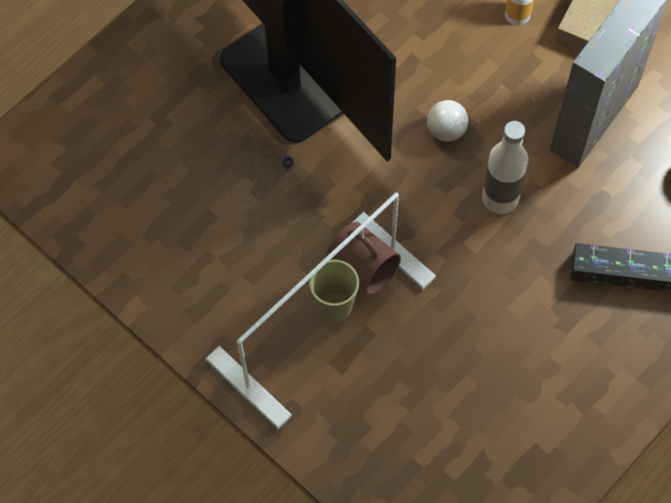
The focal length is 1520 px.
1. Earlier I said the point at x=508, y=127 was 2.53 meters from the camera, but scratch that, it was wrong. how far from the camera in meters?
2.24
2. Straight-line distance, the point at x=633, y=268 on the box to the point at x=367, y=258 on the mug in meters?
0.43
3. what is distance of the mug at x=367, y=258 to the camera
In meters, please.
2.27
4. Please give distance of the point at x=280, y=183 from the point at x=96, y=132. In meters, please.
0.32
